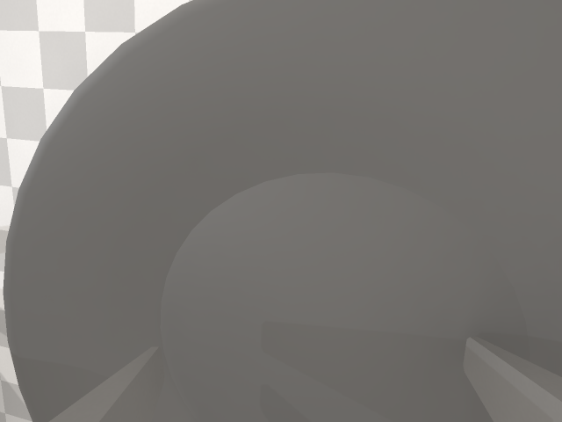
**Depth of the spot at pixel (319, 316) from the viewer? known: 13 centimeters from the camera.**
13 centimeters

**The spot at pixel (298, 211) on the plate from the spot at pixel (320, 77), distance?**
4.9 centimeters

